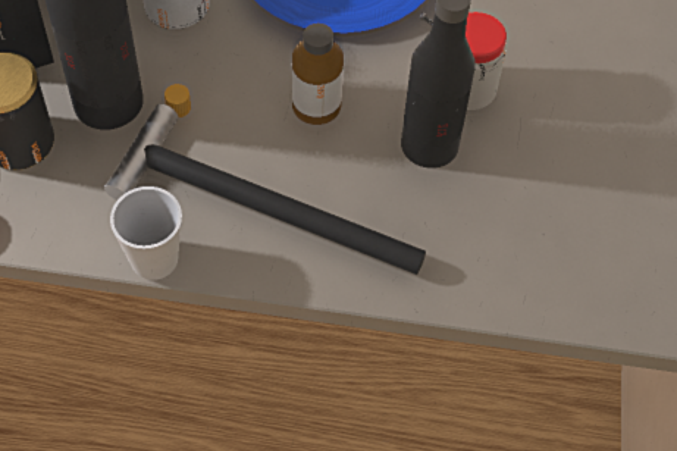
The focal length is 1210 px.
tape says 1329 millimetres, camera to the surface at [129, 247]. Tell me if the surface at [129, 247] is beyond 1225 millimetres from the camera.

yes

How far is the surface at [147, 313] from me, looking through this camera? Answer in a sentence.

The z-distance from the camera to the surface at [147, 313] is 2443 millimetres.

